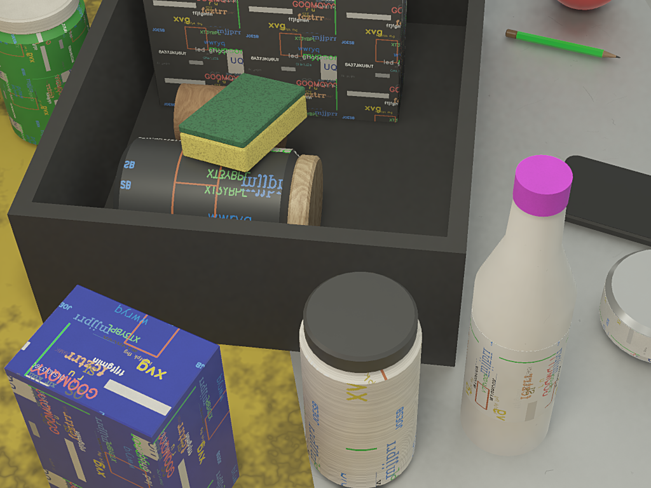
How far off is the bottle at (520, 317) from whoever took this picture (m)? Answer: Approx. 0.658 metres
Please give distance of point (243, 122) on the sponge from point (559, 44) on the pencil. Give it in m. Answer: Approx. 0.368 metres
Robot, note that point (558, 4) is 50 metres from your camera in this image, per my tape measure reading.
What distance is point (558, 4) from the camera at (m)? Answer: It looks closer to 1.093 metres, so I'd double-check that 50 metres.
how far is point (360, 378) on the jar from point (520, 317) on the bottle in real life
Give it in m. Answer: Approx. 0.098 metres
